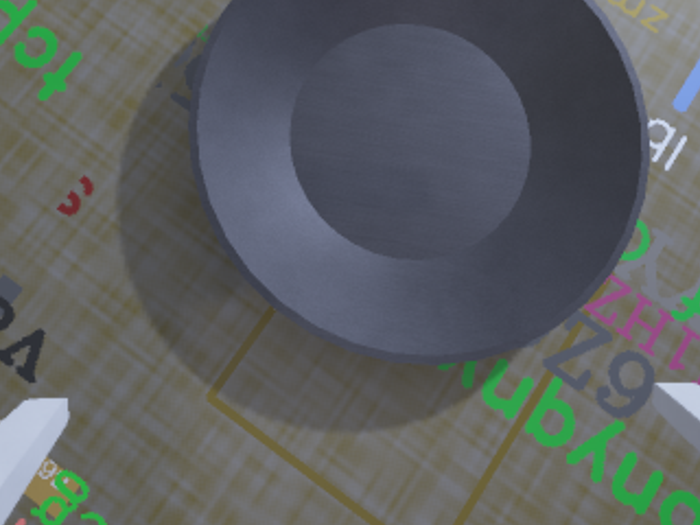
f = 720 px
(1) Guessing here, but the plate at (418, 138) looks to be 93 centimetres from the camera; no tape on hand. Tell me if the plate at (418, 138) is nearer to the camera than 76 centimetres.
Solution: Yes
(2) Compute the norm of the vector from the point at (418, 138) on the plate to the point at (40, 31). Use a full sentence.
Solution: From the point at (418, 138) on the plate to the point at (40, 31) it is 15 centimetres.
